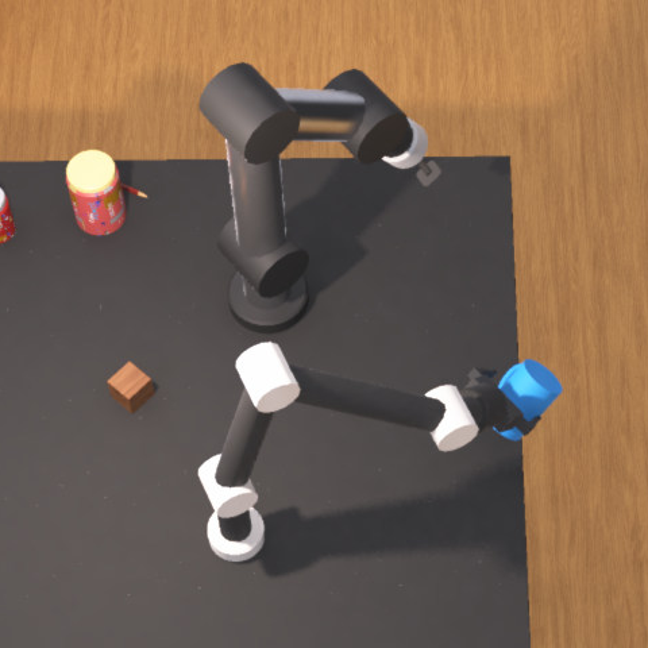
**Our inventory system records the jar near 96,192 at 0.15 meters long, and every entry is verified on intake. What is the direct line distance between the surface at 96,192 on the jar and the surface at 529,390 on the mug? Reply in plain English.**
The distance from the surface at 96,192 on the jar to the surface at 529,390 on the mug is 0.82 meters.

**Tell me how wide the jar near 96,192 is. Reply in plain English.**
Edge to edge, the jar near 96,192 spans 0.08 meters.

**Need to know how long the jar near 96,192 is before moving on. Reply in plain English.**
The span of the jar near 96,192 along its longest direction is 0.15 meters.

